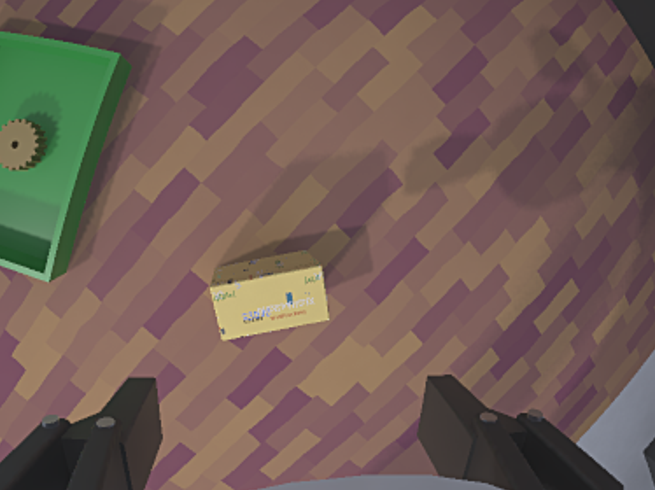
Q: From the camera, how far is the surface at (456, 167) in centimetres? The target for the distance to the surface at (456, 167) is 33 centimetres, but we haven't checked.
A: 38.1
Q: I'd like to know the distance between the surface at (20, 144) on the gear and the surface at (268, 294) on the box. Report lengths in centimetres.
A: 23.2
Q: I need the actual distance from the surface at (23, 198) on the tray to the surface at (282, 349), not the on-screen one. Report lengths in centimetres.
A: 26
